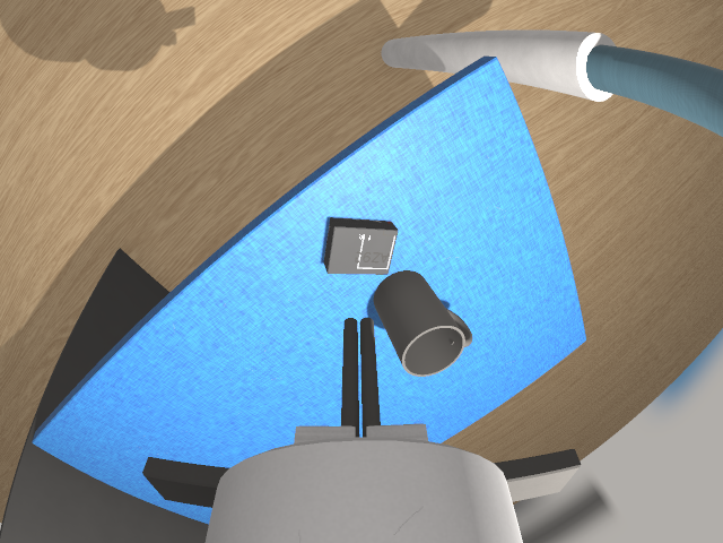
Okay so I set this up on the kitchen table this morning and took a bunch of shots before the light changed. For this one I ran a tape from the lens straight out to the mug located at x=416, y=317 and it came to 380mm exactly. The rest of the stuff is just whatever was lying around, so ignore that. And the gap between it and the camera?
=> 380mm
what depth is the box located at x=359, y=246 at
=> around 389mm
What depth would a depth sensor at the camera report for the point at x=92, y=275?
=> around 1079mm
